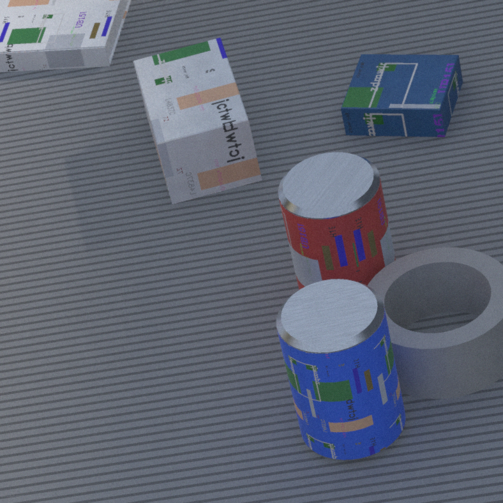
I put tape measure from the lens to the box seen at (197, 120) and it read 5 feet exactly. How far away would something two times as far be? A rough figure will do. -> 10 feet
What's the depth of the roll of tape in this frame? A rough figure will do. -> ~5 feet
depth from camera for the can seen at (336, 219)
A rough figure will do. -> ~5 feet
